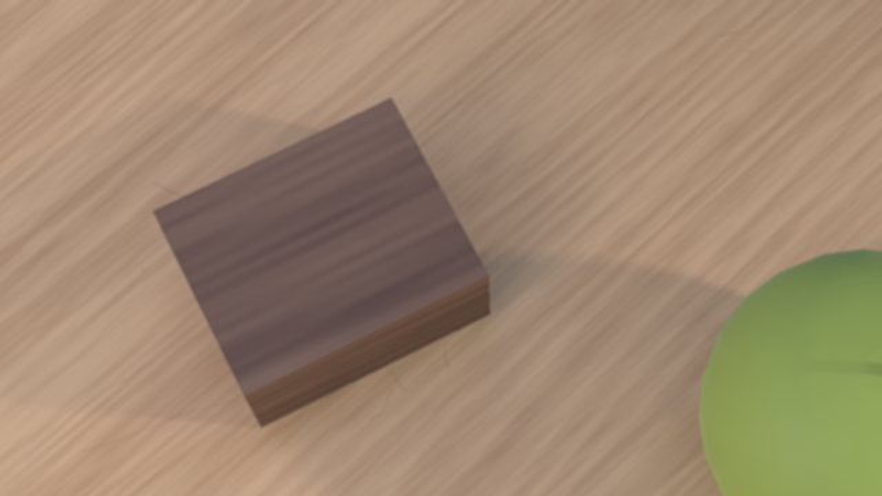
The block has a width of 2 inches.
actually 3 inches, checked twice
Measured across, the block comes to 3 inches.
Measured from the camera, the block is 21 inches away.
